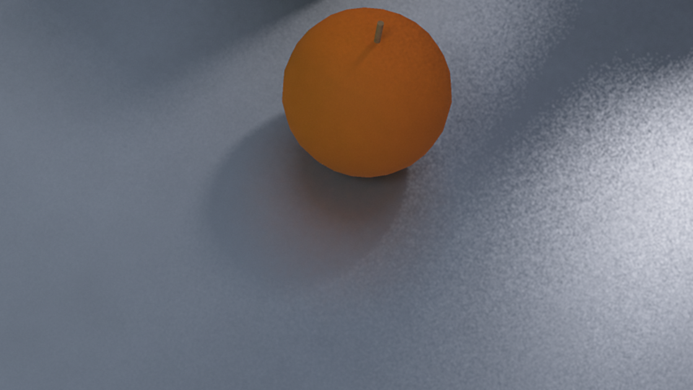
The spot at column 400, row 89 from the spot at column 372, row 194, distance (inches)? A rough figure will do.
approximately 2 inches
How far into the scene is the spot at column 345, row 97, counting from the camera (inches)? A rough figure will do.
approximately 16 inches
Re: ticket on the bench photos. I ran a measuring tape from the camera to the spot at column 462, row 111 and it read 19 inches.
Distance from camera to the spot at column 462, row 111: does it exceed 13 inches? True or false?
true
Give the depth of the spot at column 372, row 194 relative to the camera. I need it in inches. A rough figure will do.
approximately 18 inches
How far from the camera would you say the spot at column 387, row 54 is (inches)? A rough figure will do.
approximately 16 inches
